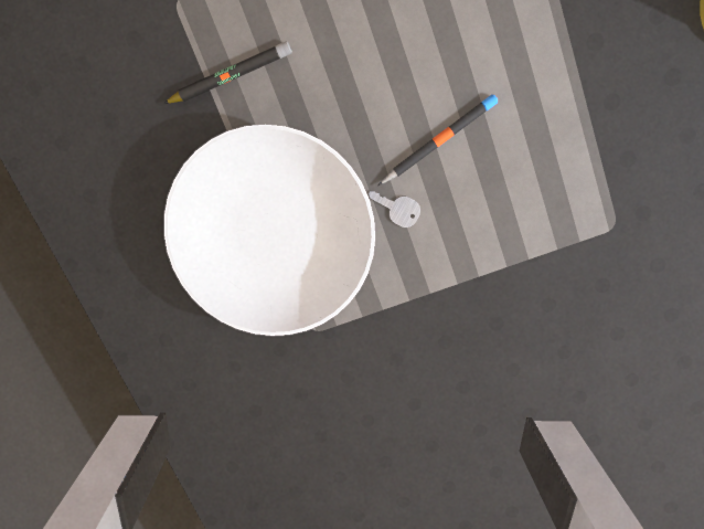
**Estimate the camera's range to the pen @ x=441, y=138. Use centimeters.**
It's 38.3 centimeters away.

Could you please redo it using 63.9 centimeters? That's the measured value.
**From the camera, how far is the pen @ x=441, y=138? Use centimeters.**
The depth is 63.9 centimeters.

